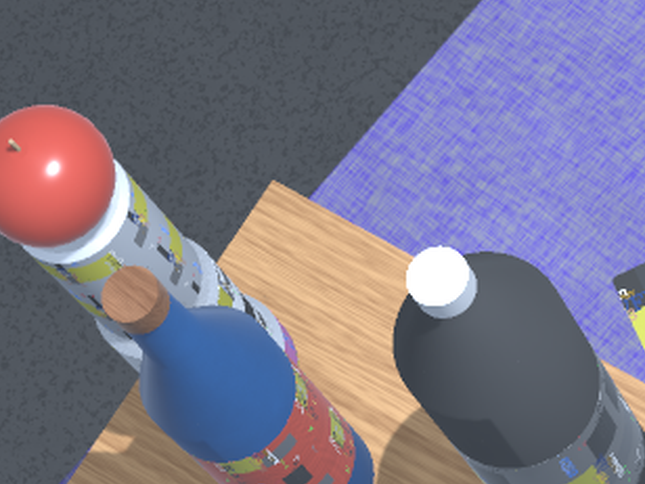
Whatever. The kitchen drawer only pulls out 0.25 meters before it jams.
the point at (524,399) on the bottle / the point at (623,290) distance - 0.3 meters.
